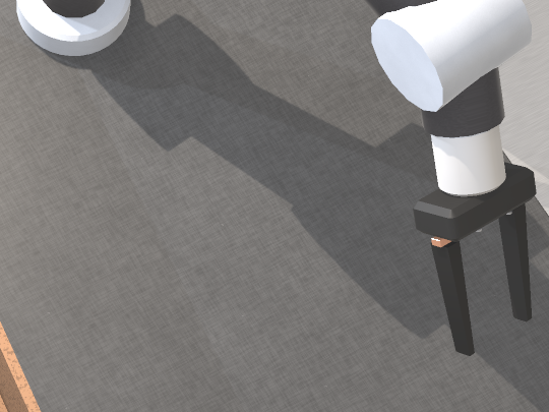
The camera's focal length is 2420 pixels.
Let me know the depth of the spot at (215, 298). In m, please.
2.15 m.
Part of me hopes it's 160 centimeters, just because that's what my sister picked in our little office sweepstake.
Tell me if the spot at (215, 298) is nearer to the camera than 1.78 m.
No.
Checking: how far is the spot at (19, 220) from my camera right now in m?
2.16 m.
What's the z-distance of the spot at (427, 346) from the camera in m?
2.15 m.
